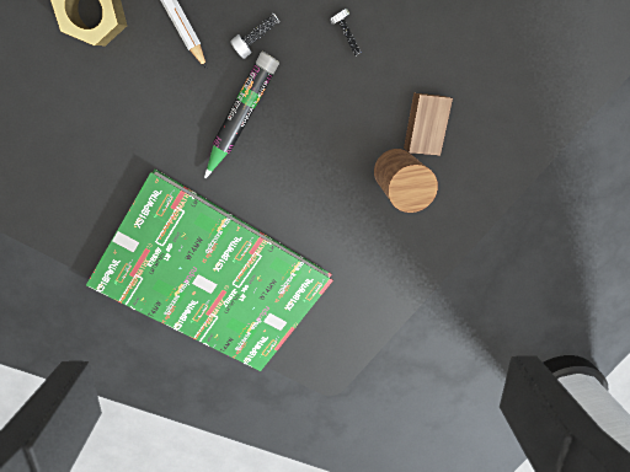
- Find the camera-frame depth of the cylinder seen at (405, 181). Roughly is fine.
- 31 cm
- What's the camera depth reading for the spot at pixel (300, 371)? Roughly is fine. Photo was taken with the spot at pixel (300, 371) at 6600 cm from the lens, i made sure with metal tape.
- Roughly 45 cm. The 6600 cm figure must have the wrong number or unit.
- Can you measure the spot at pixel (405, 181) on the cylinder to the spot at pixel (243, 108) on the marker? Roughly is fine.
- 13 cm
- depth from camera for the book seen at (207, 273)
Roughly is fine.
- 38 cm
